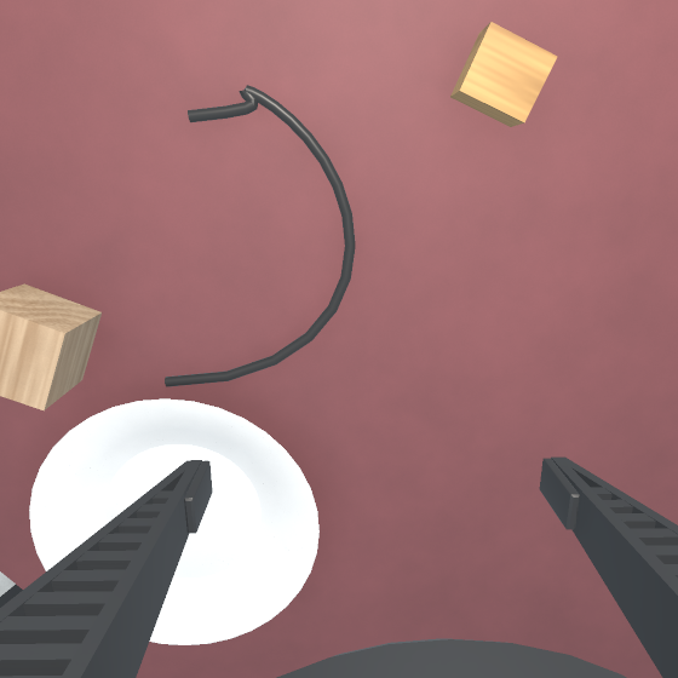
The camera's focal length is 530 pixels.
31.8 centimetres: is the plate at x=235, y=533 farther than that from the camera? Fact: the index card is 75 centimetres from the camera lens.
Yes
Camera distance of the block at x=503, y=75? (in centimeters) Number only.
28.4
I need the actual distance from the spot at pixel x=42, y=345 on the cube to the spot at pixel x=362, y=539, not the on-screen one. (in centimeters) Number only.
25.3
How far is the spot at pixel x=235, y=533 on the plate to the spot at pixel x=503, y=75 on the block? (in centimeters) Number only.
34.2
